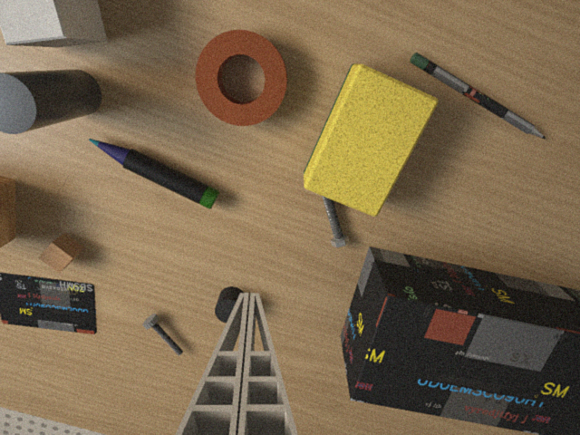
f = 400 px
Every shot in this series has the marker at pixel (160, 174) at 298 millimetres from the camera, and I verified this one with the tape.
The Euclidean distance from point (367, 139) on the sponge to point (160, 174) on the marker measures 151 millimetres.
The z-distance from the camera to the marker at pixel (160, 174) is 298 millimetres.
